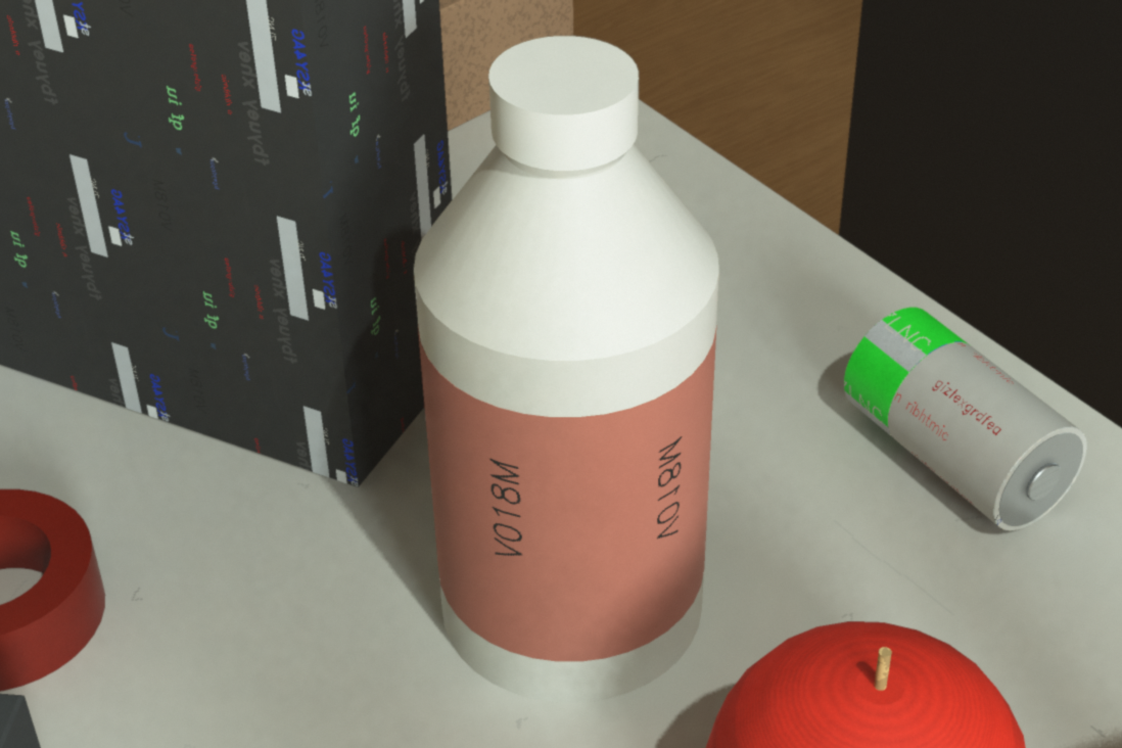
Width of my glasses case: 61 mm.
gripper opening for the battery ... 32 mm
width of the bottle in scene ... 64 mm
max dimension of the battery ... 68 mm
